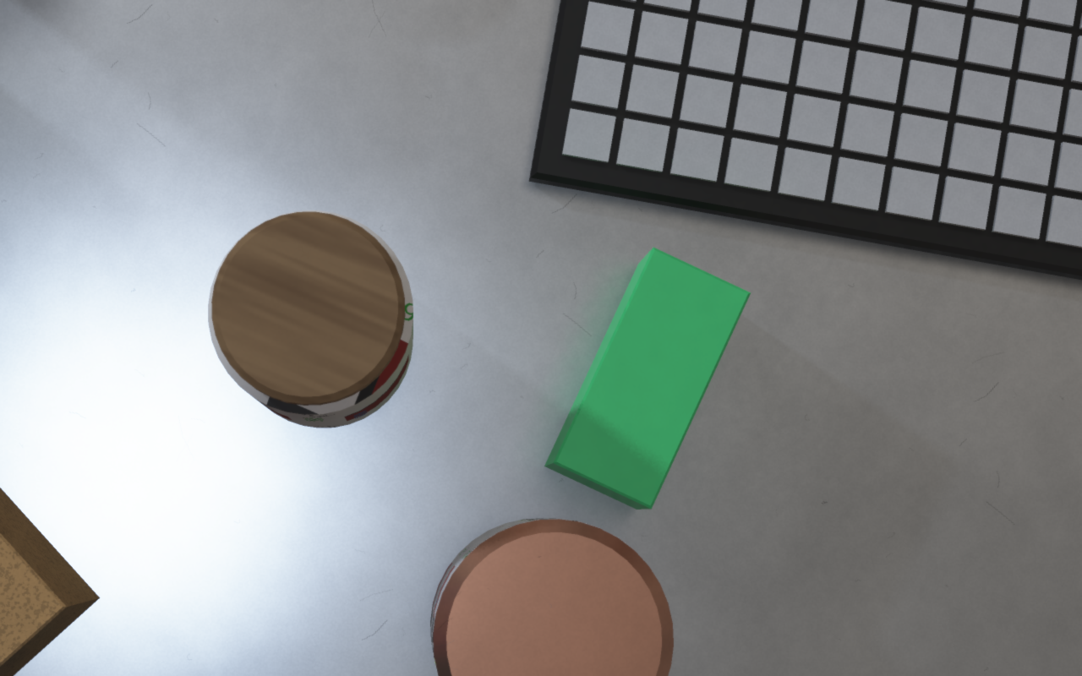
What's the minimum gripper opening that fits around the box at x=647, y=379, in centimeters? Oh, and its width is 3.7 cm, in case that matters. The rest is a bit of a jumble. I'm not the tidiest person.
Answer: 3.7 cm
